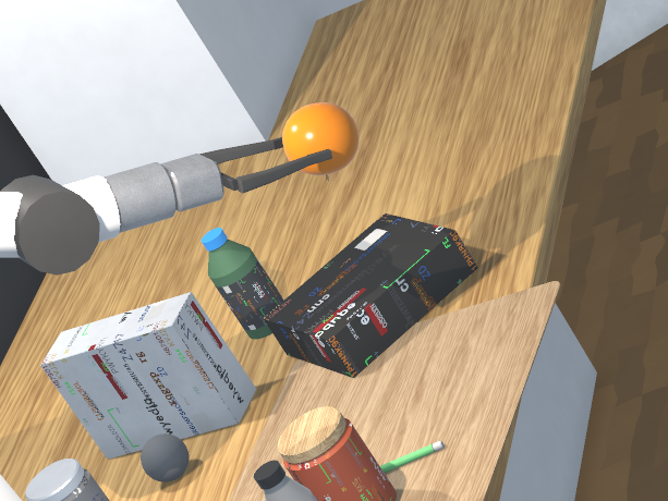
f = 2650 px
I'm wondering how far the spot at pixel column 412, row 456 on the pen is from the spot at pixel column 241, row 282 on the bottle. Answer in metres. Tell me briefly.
Roughly 0.5 m in a straight line.

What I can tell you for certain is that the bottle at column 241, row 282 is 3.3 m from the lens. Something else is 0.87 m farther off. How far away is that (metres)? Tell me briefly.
Going by the figure you gave, it's 4.17 m.

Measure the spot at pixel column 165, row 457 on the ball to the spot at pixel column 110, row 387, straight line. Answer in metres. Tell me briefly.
I get 0.14 m.

